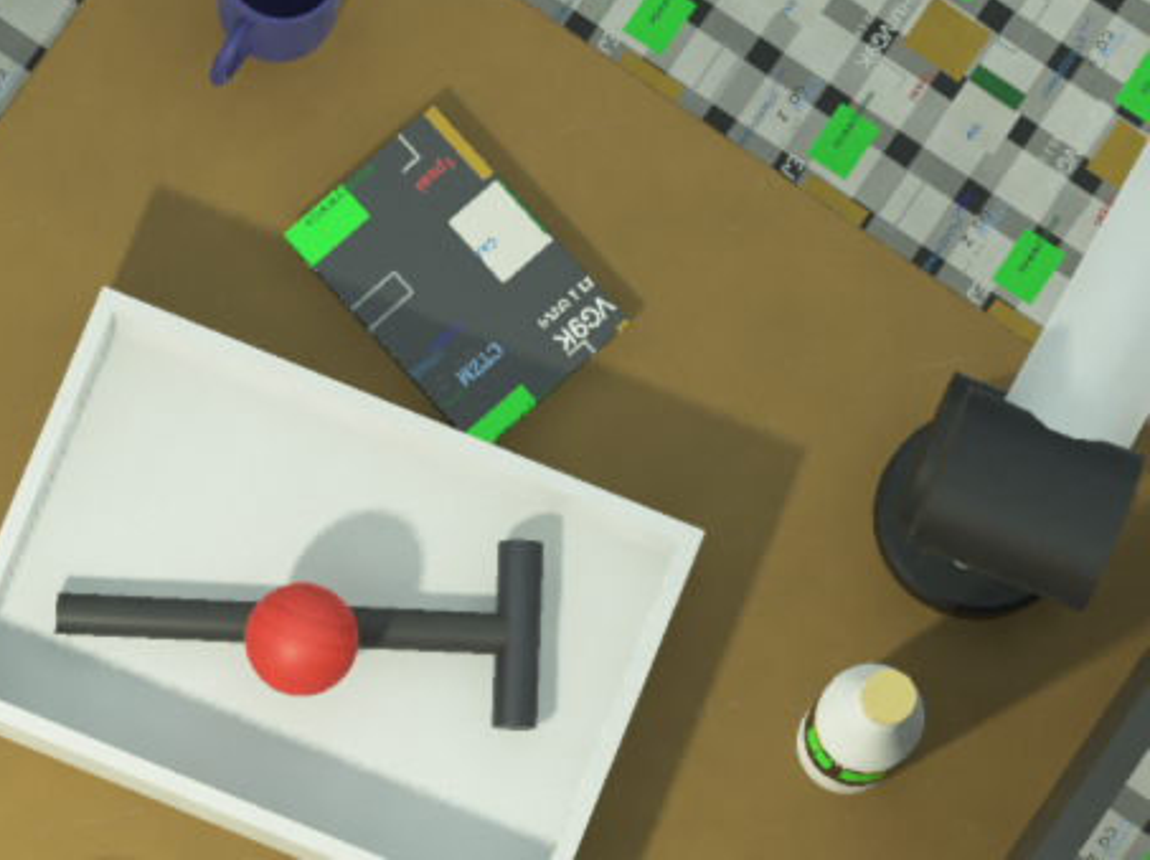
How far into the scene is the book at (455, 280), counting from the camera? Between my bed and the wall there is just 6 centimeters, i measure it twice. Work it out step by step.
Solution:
Physical size ≈ 17.6 cm
Opposite edges: (359, 171), (555, 390)
Size in pixels = √((555 − 359)² + (390 − 171)²) = 294 px
Focal length ≈ 7920 px
Depth = focal length × physical size / size in pixels = 7920 × 17.6 / 294 = 474.1 cm
